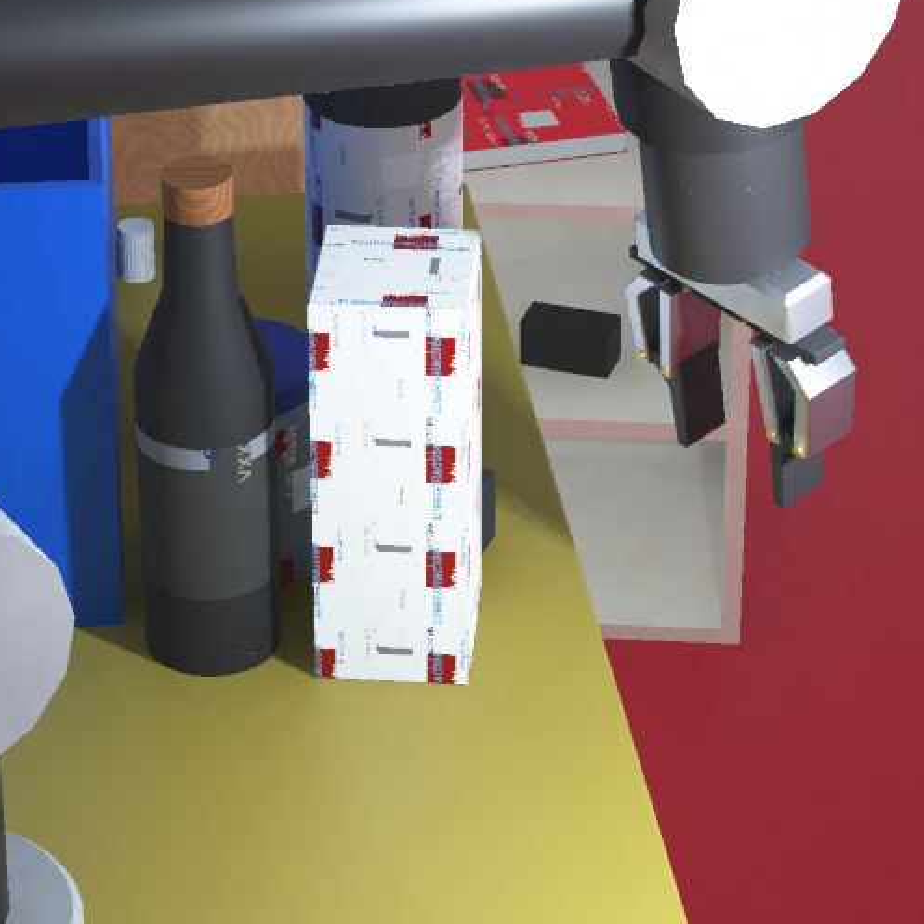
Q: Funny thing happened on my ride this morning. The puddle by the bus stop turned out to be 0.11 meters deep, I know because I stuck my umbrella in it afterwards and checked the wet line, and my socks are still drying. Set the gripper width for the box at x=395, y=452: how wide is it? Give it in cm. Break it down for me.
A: Distance ≈ 165.5 cm
Edges: (311, 454), (478, 454)
Apparent span = 478 - 311 = 167 px
Focal length ≈ 3950 px
Real span = distance * apparent span / focal length = 165.5 * 167 / 3950 = 7.0 cm
